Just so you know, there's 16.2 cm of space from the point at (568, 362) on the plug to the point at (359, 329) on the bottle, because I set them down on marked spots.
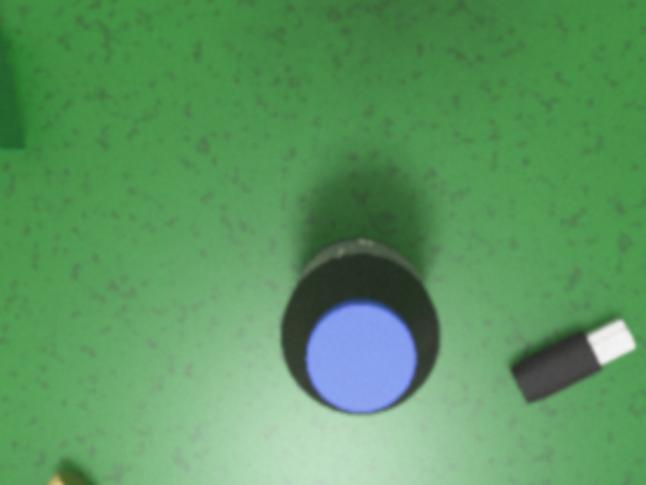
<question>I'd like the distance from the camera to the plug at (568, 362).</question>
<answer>Around 46.7 cm</answer>
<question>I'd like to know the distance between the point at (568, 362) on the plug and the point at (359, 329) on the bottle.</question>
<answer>16.2 cm</answer>
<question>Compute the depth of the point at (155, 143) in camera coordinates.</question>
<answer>Around 48 cm</answer>
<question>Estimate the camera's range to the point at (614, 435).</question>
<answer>Around 48.3 cm</answer>
